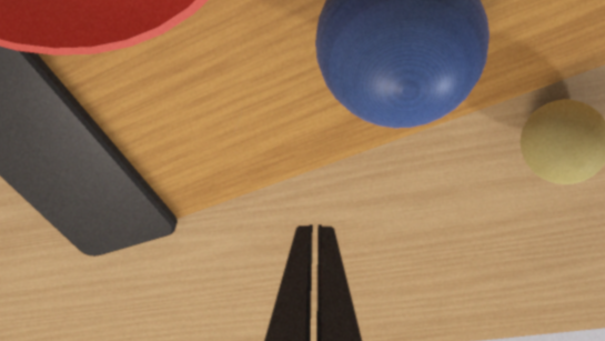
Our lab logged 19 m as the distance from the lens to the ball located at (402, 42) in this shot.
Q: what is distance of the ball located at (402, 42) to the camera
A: That 19 m doesn't fit this picture. I'd estimate 19.4 cm.
